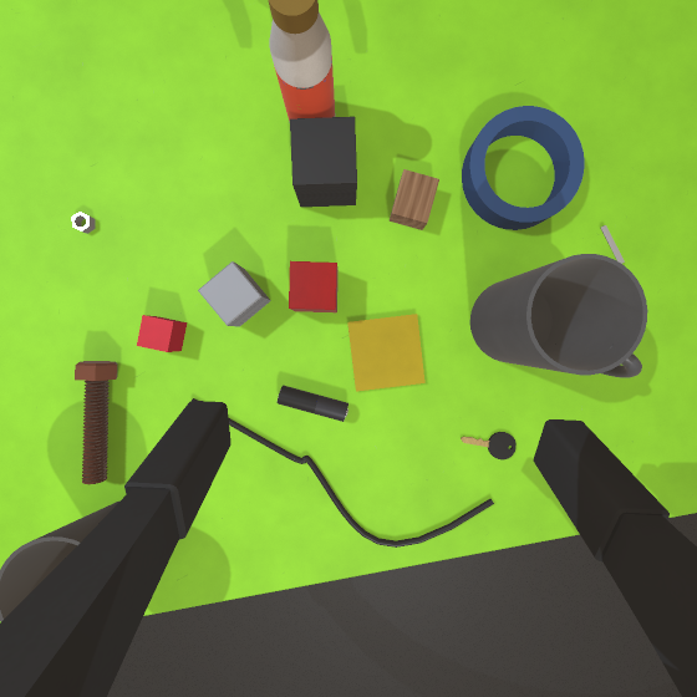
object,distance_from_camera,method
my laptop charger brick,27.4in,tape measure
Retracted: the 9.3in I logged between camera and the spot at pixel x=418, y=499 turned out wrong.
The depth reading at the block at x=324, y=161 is 11.7in.
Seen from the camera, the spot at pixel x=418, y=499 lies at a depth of 14.2in.
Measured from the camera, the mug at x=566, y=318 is 12.9in away.
